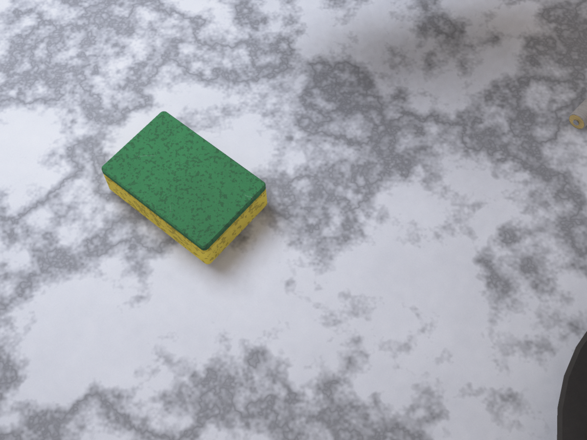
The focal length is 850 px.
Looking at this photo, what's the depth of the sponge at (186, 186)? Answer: approximately 24 inches
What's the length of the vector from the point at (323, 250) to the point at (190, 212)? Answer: approximately 4 inches
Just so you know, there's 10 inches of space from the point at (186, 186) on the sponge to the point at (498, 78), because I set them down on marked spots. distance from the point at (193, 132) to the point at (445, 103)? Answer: approximately 7 inches
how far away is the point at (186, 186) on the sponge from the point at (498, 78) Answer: 10 inches
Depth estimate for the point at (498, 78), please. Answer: approximately 25 inches
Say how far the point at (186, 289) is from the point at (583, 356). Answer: approximately 10 inches
